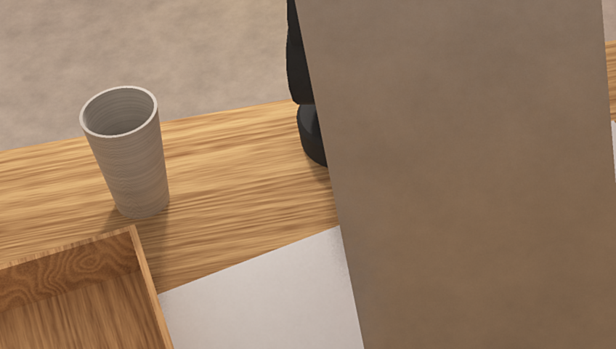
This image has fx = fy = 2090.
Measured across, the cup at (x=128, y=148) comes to 0.06 m.
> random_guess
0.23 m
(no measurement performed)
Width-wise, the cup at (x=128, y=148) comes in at 0.06 m.
